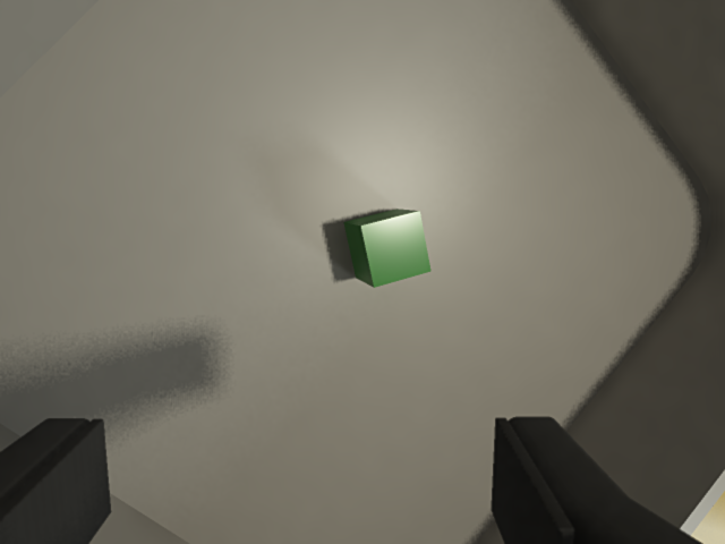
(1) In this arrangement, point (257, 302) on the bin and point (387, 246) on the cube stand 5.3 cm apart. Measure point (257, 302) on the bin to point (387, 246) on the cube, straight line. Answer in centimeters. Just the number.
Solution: 5.3
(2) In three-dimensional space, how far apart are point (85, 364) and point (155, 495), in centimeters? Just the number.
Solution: 5.6
